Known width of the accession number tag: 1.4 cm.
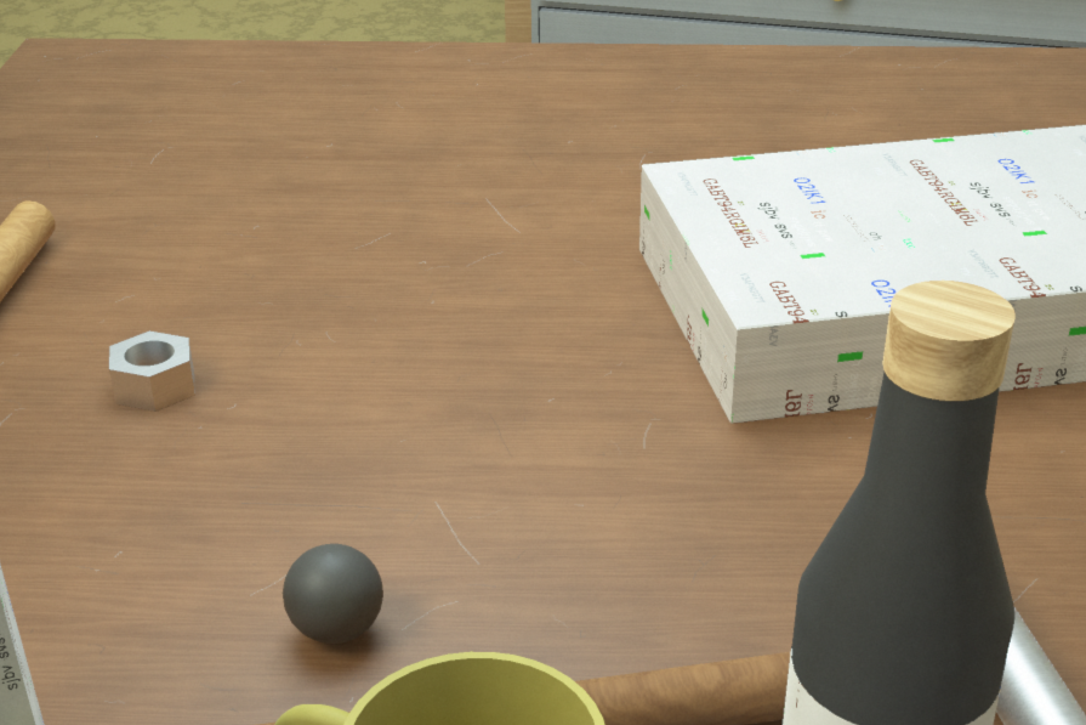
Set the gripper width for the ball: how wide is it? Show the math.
Depth ≈ 61.8 cm
Edges: (283, 593), (382, 593)
Span in pixels = 382 − 283 = 99 px
Focal length ≈ 1580 px
True span = depth × span in pixels ÷ focal length = 61.8 × 99 ÷ 1580 = 3.9 cm
